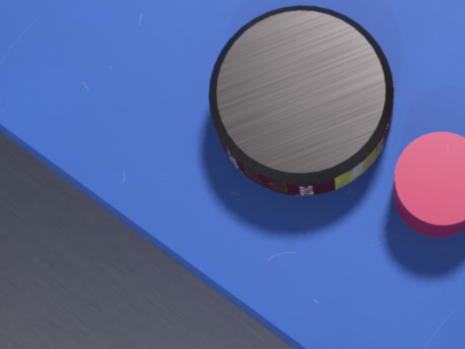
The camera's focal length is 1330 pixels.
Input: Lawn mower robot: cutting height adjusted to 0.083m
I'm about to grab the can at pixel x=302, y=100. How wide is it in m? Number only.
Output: 0.084
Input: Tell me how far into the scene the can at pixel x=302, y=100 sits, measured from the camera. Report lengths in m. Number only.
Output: 0.606
